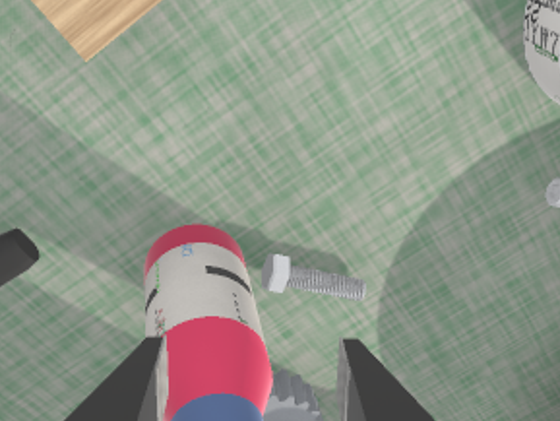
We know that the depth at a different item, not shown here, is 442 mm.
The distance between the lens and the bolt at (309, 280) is 292 mm.
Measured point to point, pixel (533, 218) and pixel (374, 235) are 73 mm apart.
